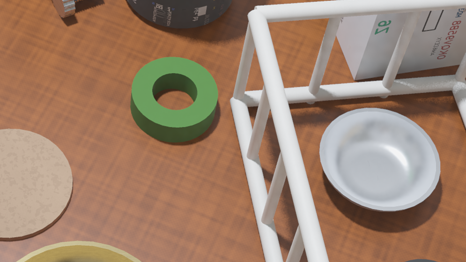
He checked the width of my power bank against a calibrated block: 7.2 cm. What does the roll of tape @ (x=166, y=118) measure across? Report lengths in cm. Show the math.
Distance from the camera ≈ 80.3 cm
Opposite edges: (131, 91), (215, 108)
Apparent span = √((215 − 131)² + (108 − 91)²) = 86 px
Focal length ≈ 1150 px
True span = distance from the camera × apparent span / focal length = 80.3 × 86 / 1150 = 6.0 cm
